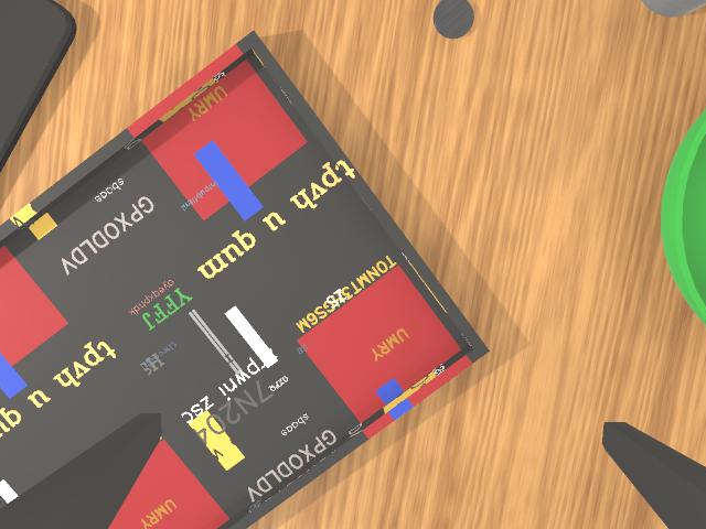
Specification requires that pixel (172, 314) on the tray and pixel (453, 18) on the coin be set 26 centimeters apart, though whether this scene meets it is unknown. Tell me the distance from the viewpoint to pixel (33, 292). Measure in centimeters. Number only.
28.2

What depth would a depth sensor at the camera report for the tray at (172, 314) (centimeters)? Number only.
28.6

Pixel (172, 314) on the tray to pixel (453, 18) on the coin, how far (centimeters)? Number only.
19.6

